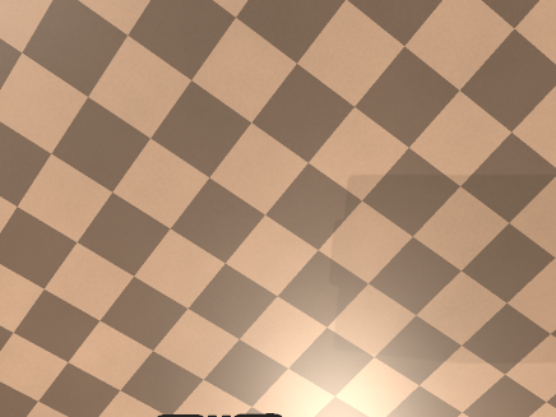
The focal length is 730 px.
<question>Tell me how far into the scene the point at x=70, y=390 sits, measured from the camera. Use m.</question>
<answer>0.229</answer>
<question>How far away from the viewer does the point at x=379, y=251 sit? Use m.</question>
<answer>0.214</answer>
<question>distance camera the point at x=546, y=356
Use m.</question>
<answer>0.234</answer>
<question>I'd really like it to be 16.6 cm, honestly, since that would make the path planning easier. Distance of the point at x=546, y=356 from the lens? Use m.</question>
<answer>0.234</answer>
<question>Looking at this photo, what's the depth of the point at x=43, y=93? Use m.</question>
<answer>0.188</answer>
